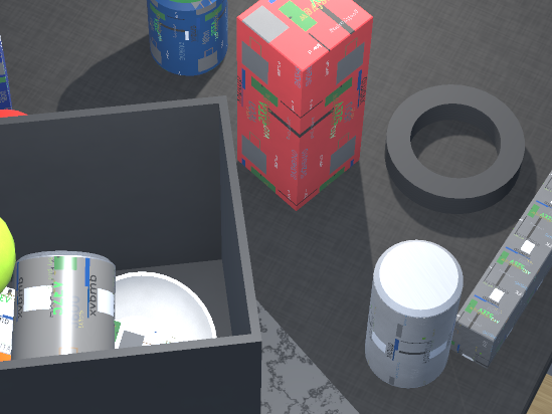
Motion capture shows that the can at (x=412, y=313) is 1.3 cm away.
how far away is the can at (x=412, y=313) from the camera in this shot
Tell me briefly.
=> It looks closer to 1.3 m, so I'd double-check that 1.3 cm.
